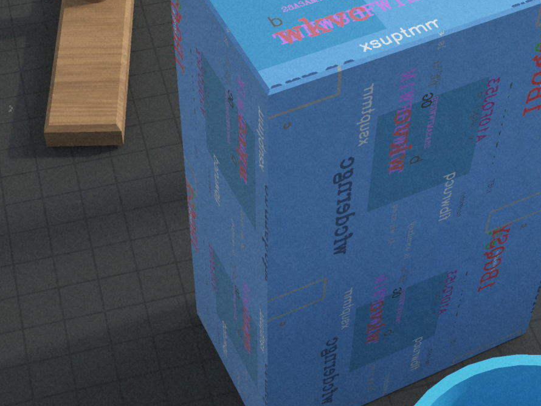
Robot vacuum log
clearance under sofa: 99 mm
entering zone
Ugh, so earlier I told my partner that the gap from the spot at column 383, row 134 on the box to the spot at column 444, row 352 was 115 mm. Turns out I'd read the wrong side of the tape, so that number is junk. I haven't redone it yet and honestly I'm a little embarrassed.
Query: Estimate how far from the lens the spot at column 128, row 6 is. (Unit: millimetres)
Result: 477
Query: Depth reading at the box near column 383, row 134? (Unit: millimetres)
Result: 263
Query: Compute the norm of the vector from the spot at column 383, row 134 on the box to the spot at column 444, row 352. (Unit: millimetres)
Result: 127
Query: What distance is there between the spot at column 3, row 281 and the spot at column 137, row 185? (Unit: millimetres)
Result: 63
